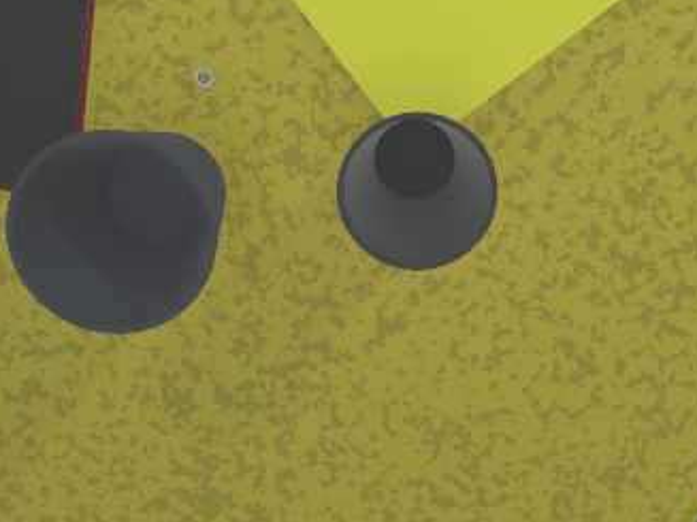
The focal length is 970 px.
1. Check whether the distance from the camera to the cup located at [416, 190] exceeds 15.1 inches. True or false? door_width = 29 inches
True.
